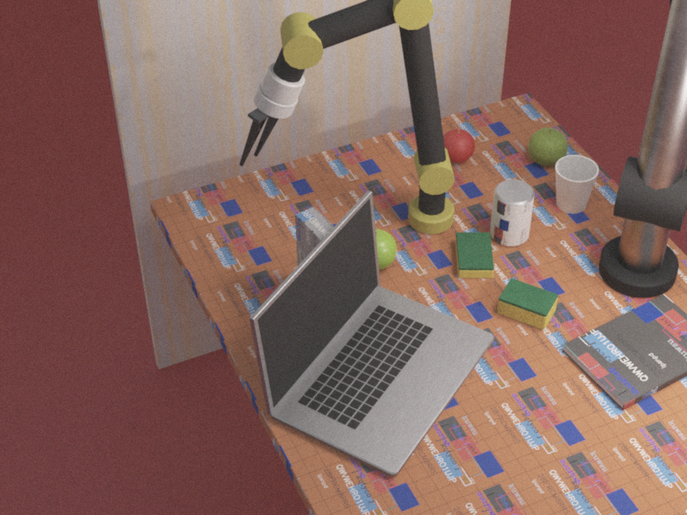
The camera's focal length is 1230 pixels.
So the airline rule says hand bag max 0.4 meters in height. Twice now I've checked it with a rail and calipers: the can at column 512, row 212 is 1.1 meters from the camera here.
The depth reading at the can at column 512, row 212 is 1.1 meters.
